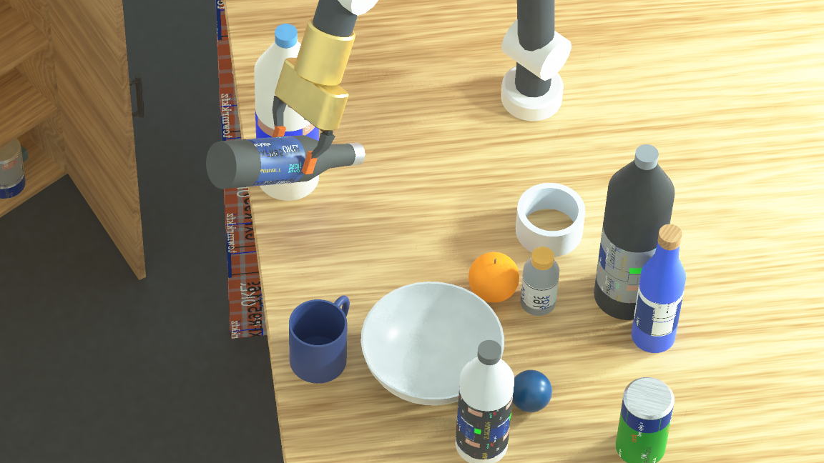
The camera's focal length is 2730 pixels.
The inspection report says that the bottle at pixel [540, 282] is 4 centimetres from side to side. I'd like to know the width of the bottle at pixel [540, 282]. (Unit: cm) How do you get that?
Physical size ≈ 4.0 cm (from the question)
So the width is 4.0 cm.
